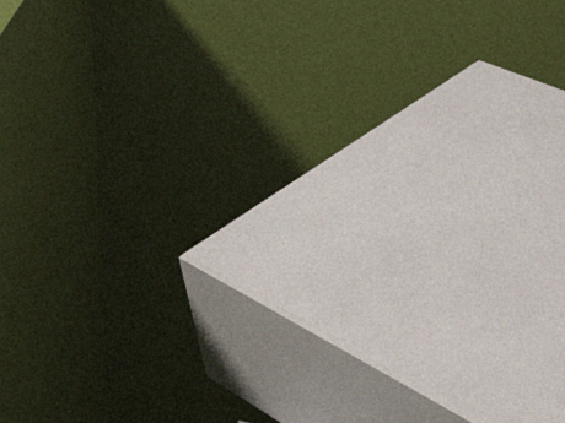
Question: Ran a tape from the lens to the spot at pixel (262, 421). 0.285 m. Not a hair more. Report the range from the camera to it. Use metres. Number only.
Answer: 0.285

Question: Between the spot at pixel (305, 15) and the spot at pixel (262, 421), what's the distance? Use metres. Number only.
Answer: 0.076

